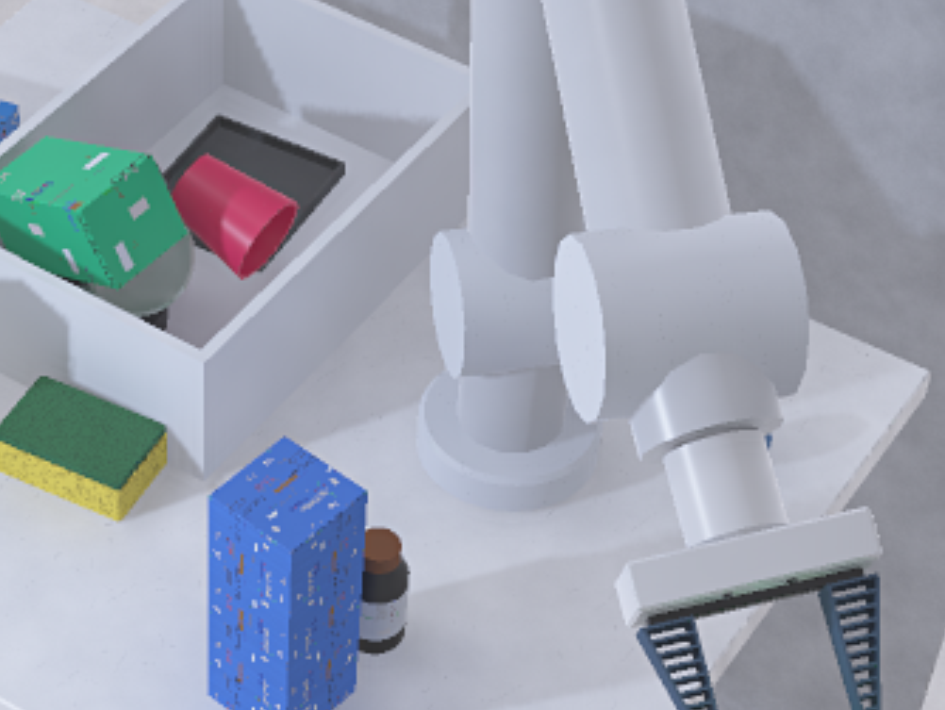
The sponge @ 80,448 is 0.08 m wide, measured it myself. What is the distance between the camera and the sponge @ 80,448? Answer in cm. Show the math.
Physical size ≈ 8.0 cm (your figure)
Edges: (58, 496), (99, 400)
Size in pixels = √((99 − 58)² + (496 − 400)²) = 104 px
Focal length ≈ 2710 px
Distance from the camera = focal length × physical size ÷ size in pixels = 2710 × 8.0 ÷ 104 = 208.5 cm
